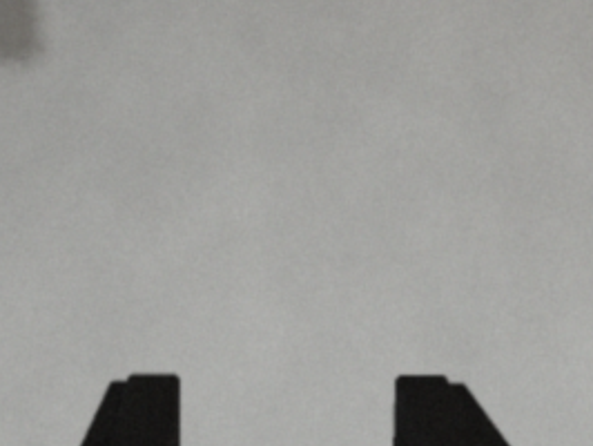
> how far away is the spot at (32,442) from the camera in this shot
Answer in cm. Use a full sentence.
The distance between the lens and the spot at (32,442) is 40.6 cm.
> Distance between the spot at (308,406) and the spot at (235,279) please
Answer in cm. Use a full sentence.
As the crow flies, the spot at (308,406) to the spot at (235,279) is 6 cm.
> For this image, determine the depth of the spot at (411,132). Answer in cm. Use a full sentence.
The spot at (411,132) is at a depth of 45.4 cm.
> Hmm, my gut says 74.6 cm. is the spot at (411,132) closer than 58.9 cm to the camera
yes
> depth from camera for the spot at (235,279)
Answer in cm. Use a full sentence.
Along the camera's viewing axis, the spot at (235,279) is 43 cm out.
